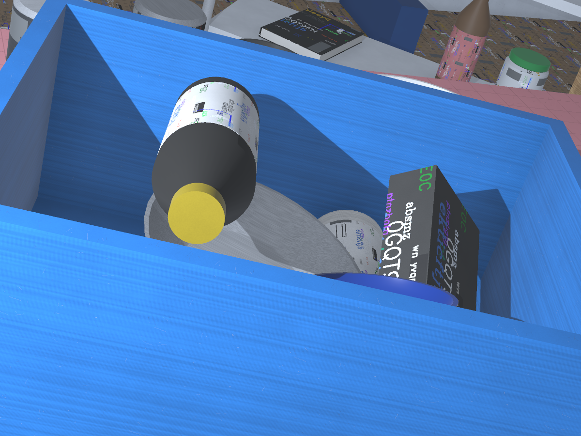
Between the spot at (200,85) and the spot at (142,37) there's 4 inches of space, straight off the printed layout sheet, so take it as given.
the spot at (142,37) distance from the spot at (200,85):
4 inches
